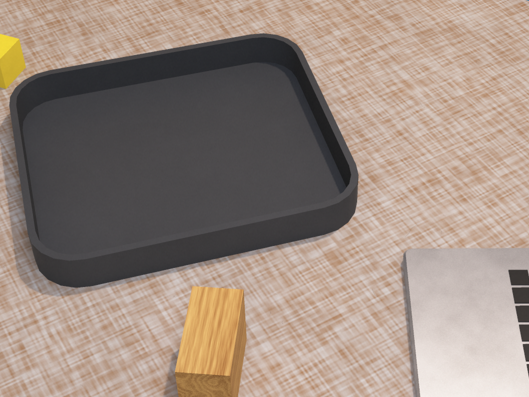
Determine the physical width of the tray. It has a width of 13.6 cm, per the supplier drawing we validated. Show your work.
Actual size = 13.6 cm (given)
There's nothing to calculate: the width is 13.6 cm.
